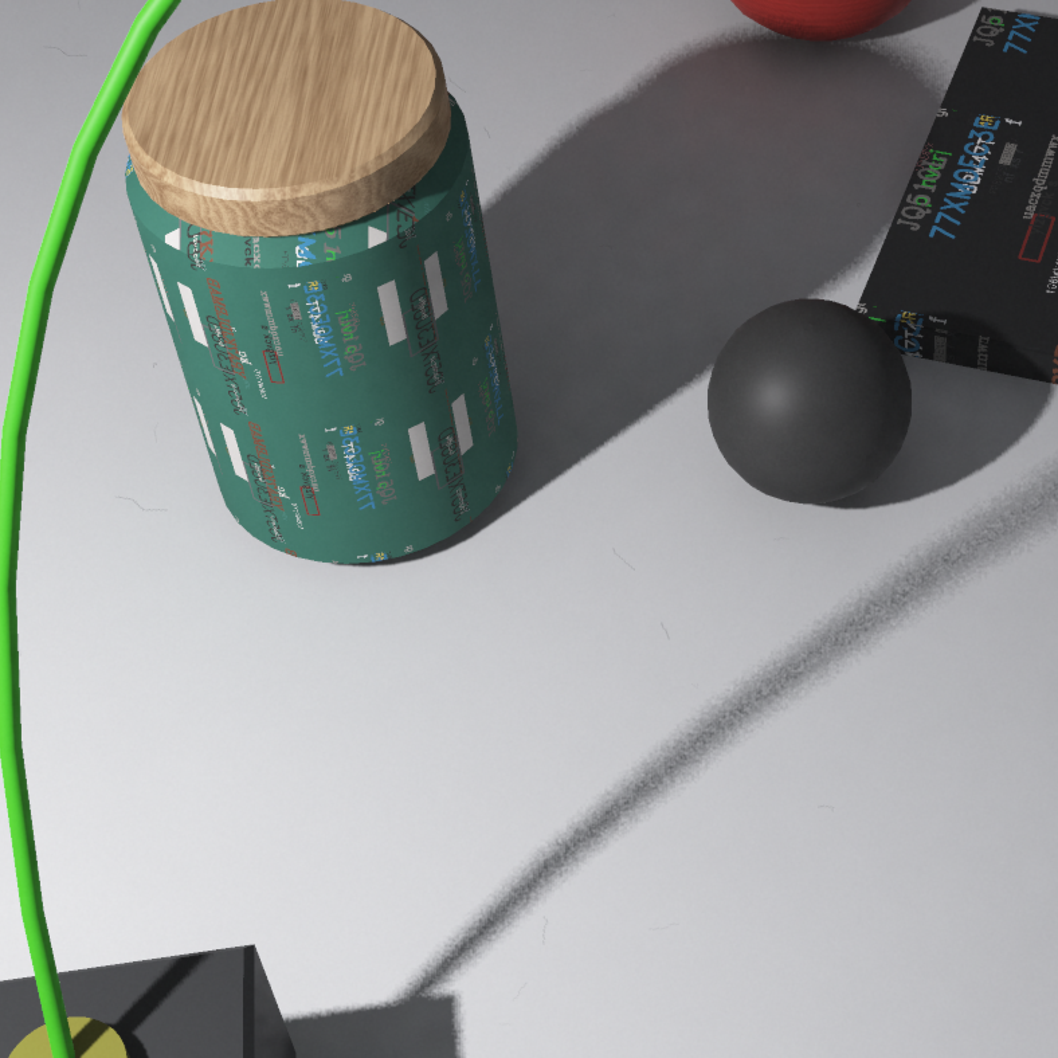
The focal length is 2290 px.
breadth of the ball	0.055 m
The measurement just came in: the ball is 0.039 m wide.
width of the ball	0.039 m
